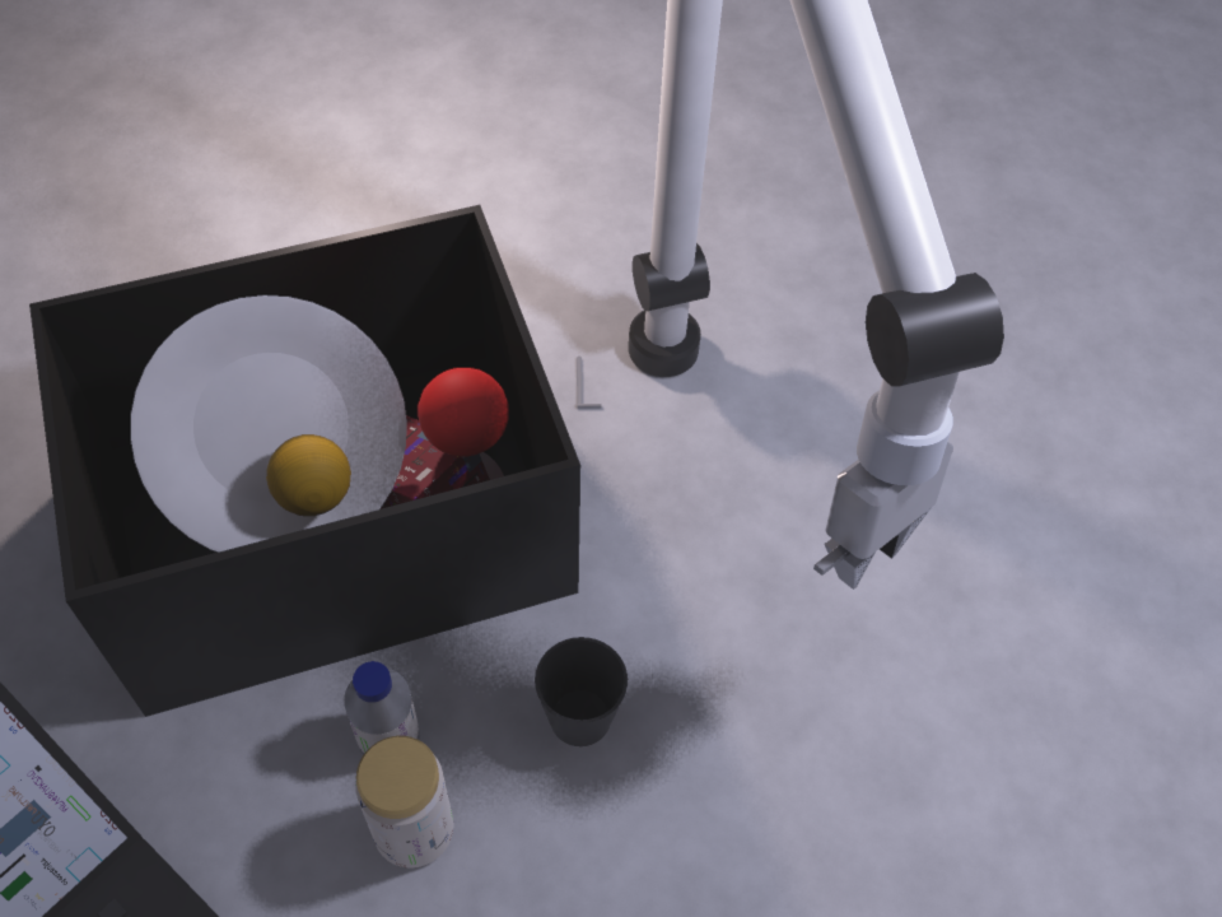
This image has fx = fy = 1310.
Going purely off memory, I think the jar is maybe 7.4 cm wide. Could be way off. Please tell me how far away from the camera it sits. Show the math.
Physical span ≈ 6.4 cm
Edges: (364, 815), (446, 787)
Span in pixels = sqrt((446 - 364)^2 + (815 - 787)^2) = 87 px
Distance = focal length * physical span / span in pixels = 1310 * 6.4 / 87 = 96.4 cm
